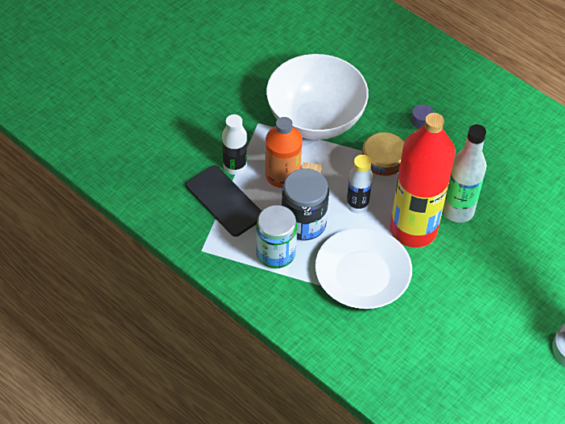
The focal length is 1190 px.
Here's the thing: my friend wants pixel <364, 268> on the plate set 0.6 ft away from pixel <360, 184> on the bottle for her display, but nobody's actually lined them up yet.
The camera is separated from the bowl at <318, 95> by 7.8 ft.
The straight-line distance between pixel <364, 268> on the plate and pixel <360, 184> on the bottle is 0.5 ft.
